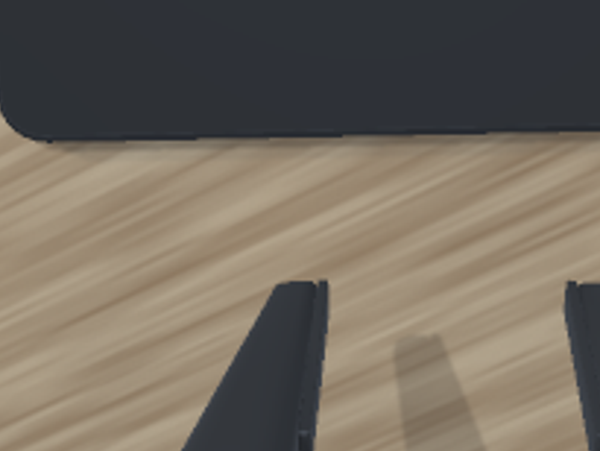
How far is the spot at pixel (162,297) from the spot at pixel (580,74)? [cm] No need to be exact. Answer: 10 cm
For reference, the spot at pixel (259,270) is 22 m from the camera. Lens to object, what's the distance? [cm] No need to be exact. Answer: It looks closer to 22 cm, so I'd double-check that 22 m.
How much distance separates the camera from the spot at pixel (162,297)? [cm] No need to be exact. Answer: 23 cm
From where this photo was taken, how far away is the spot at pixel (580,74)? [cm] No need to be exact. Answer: 19 cm
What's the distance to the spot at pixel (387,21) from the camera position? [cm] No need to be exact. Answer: 20 cm
